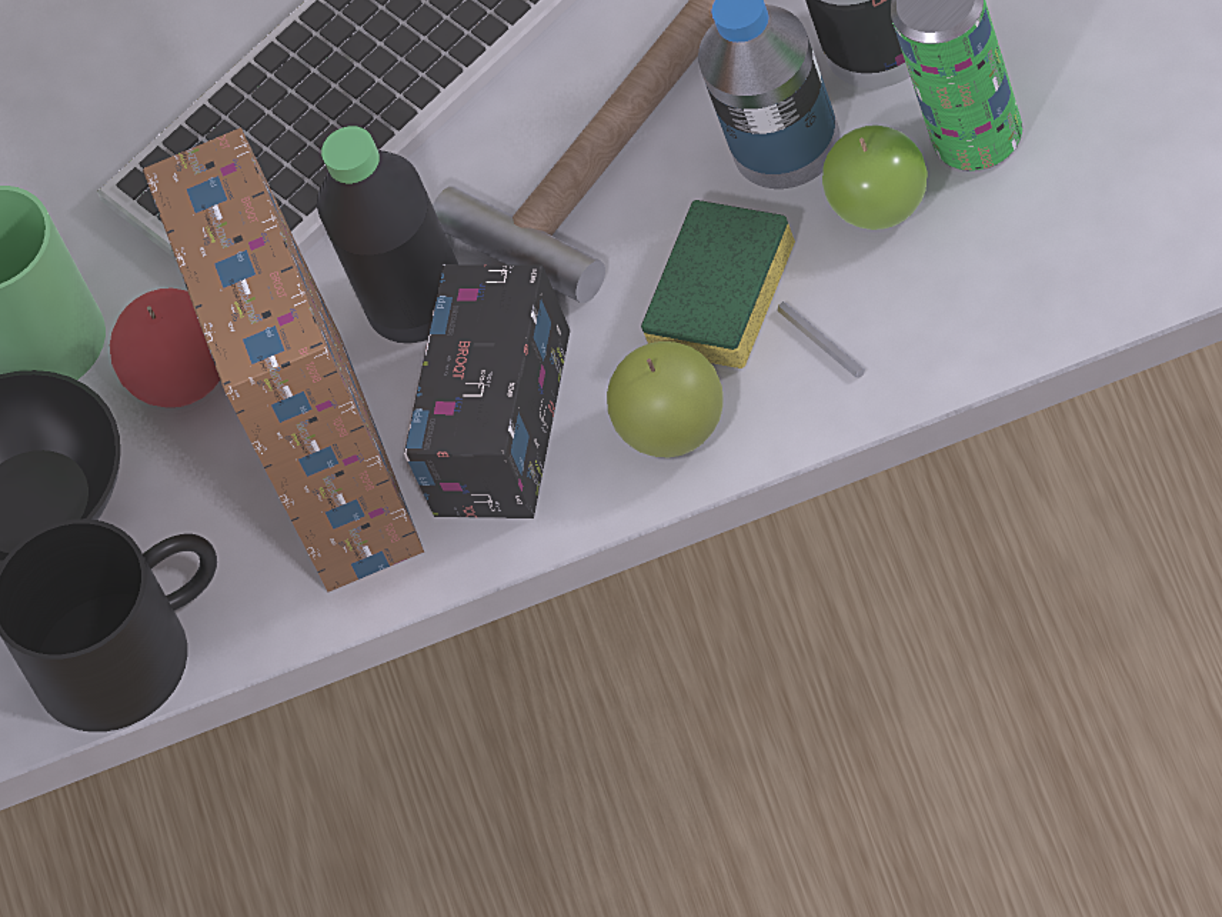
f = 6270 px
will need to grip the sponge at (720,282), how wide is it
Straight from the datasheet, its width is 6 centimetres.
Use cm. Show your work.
Real size ≈ 6.0 cm (as stated)
Answer: 6.0 cm
